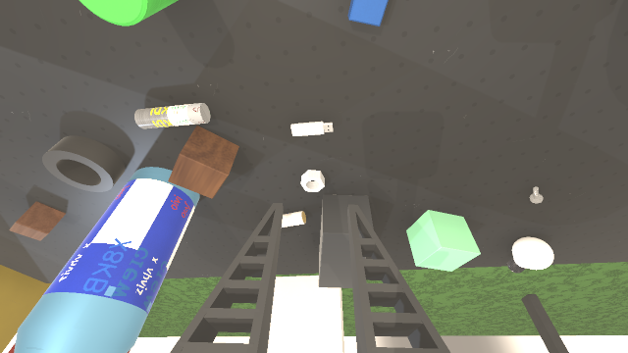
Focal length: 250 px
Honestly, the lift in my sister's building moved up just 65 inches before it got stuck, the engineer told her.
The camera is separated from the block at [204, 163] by 7 inches.
